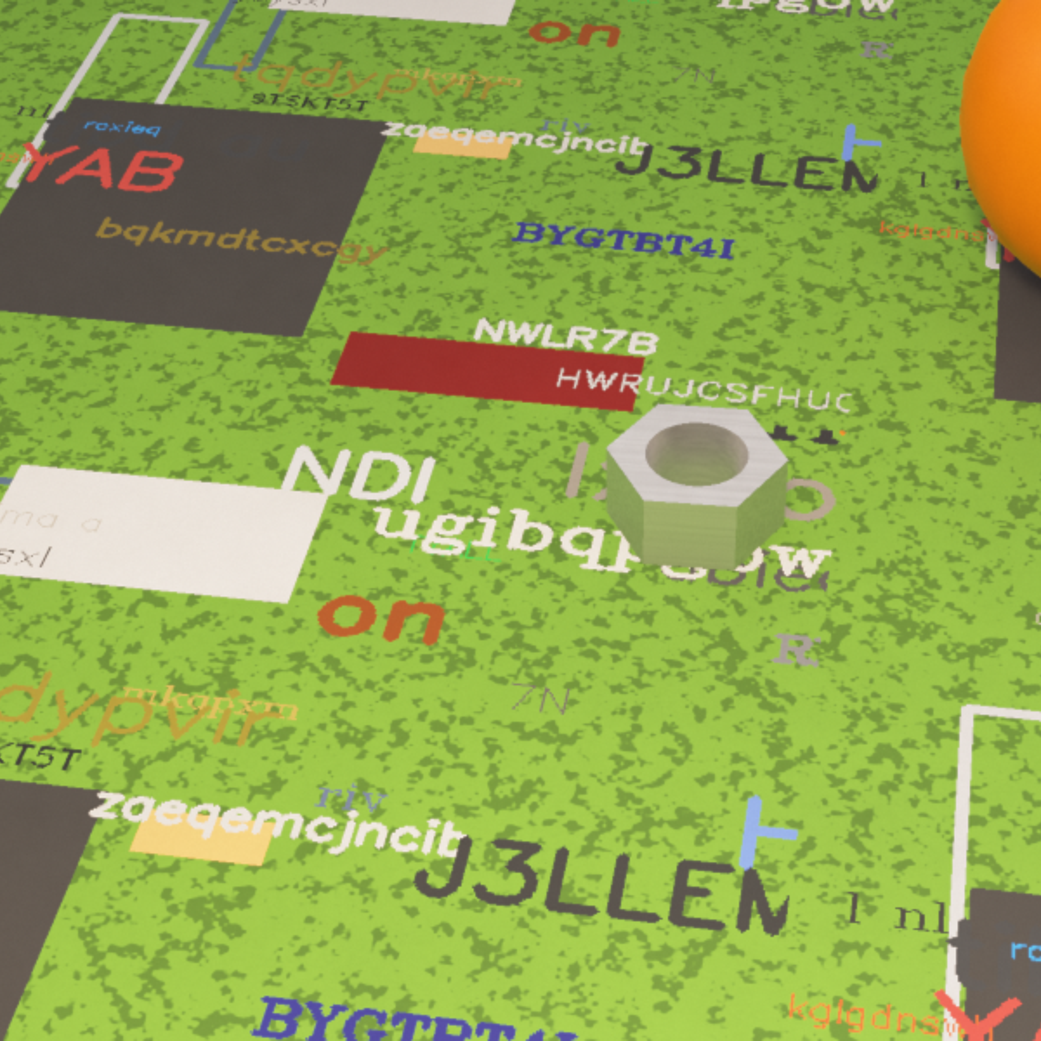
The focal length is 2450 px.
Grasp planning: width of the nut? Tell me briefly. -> Something like 0.029 m.
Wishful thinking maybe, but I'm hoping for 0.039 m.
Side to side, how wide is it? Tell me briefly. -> Just about 0.029 m.
